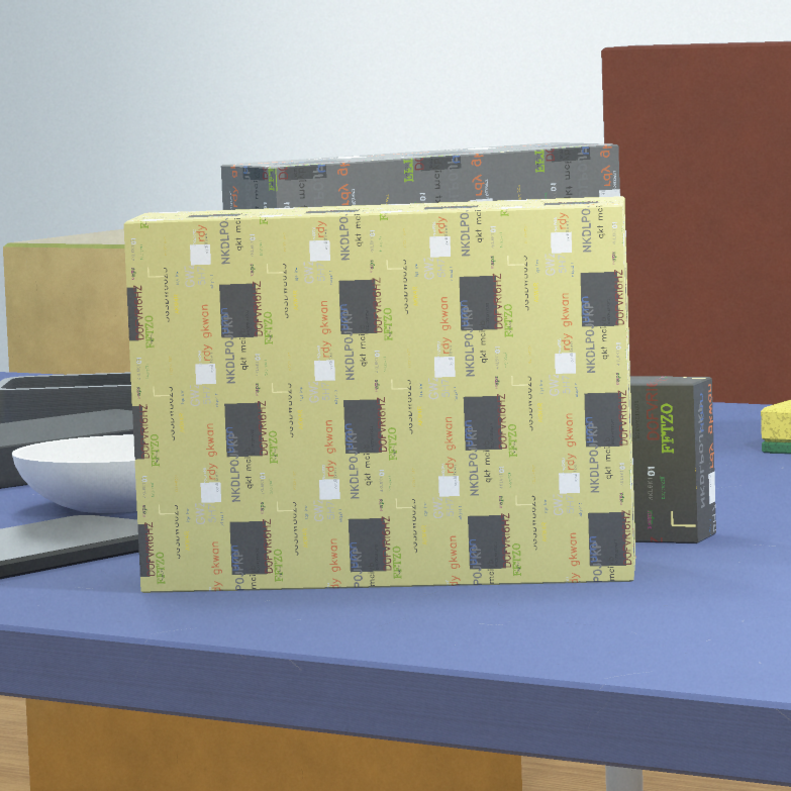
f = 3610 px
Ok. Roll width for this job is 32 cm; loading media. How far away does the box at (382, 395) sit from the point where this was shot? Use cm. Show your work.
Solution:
Physical span ≈ 21.2 cm
Endpoints: (133, 405), (629, 388)
Apparent span = √((629 - 133)² + (405 - 388)²) = 496 px
Distance from the camera = focal length · physical span / apparent span = 3610 · 21.2 / 496 = 154.3 cm
